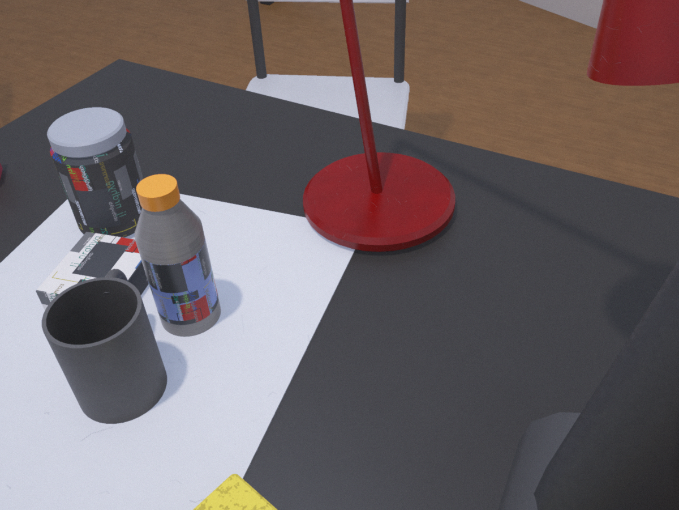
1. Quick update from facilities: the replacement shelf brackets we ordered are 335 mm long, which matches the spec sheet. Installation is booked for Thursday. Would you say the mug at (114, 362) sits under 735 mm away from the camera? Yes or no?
Yes
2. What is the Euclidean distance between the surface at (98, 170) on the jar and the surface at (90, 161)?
10 mm
